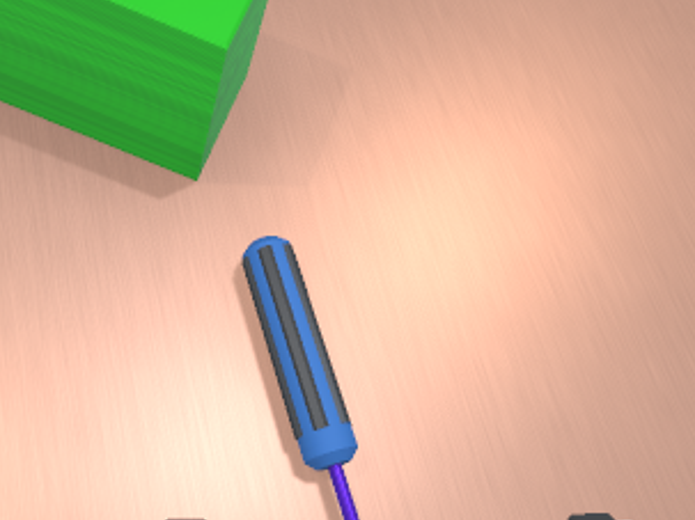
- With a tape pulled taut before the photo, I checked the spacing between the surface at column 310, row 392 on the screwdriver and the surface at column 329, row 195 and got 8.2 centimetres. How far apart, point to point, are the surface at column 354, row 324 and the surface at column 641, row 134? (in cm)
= 16.4
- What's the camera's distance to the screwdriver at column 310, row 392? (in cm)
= 20.7
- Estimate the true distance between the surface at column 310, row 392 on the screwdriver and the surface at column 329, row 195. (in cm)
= 8.2
